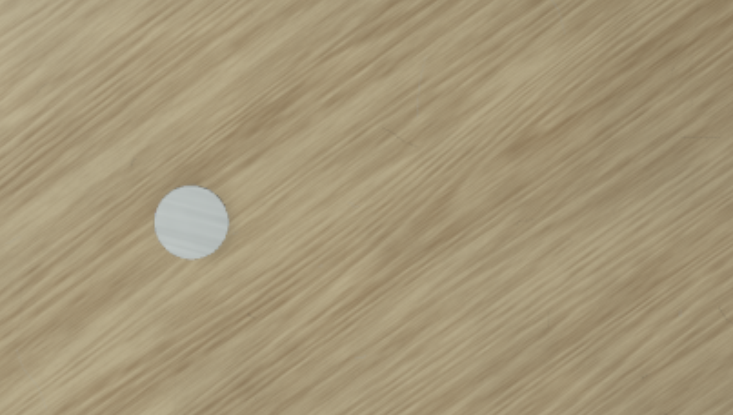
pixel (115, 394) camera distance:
350 mm
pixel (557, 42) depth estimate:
354 mm
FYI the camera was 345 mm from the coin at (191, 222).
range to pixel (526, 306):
361 mm
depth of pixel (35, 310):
345 mm
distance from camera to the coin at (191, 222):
345 mm
